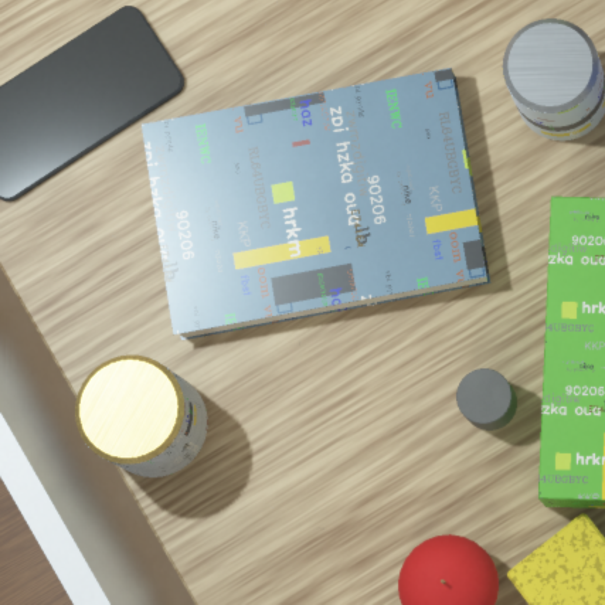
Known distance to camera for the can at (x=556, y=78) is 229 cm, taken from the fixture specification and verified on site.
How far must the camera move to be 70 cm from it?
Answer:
159 cm
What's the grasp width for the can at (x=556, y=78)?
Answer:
5 cm
